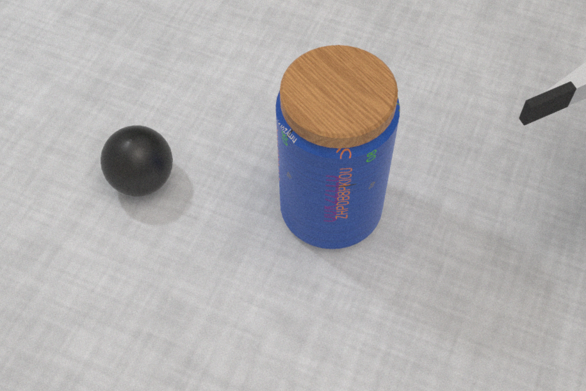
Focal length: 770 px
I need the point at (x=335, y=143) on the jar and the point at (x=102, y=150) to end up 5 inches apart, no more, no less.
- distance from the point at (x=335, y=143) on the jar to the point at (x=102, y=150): 8 inches.
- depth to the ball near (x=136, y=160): 23 inches.
